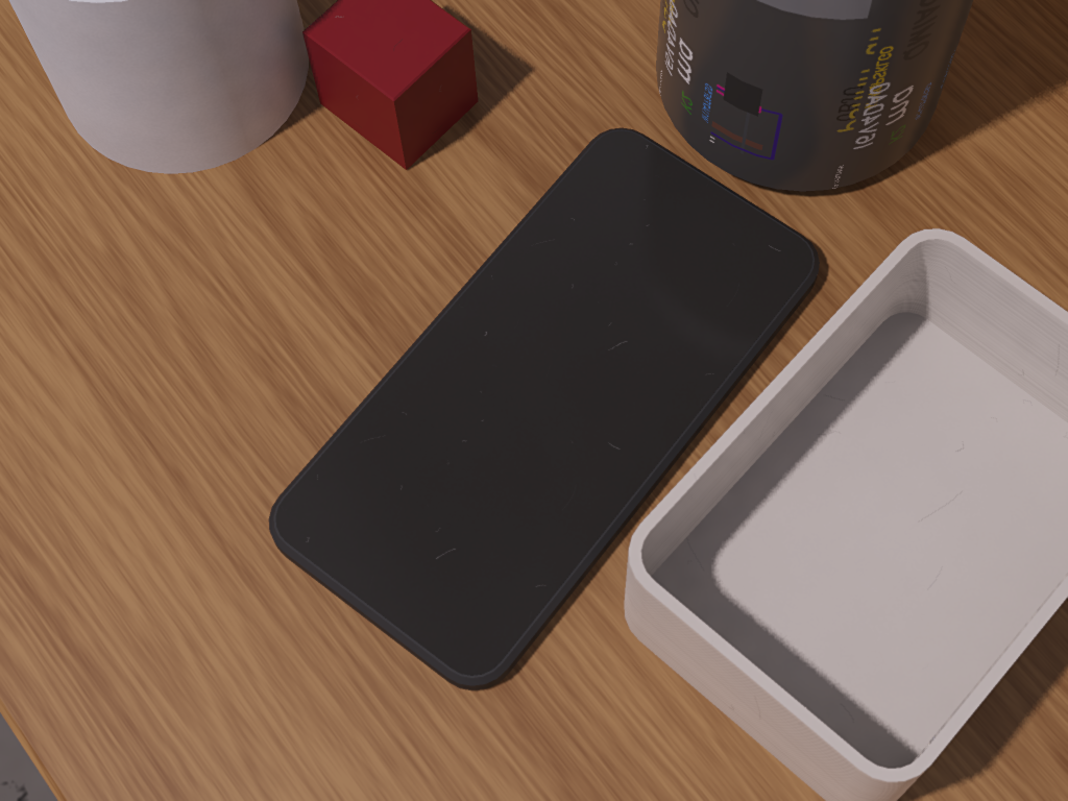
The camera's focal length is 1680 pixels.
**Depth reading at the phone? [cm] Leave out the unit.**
42.1

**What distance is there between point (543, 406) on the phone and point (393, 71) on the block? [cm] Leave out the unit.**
9.4

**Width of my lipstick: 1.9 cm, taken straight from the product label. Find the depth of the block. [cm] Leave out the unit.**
43.1

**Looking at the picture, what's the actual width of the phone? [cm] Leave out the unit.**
7.2

